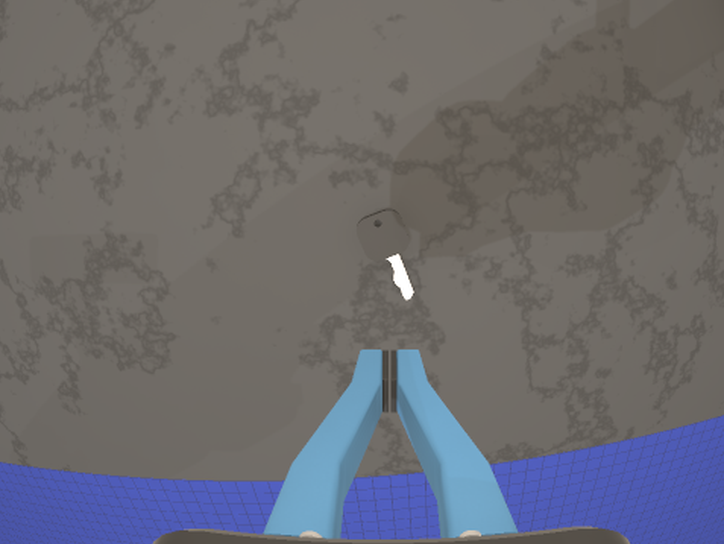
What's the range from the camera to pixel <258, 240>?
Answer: approximately 10.1 in
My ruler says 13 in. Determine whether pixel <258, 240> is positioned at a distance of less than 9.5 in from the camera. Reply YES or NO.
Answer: NO
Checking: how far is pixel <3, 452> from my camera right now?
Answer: approximately 16.3 in
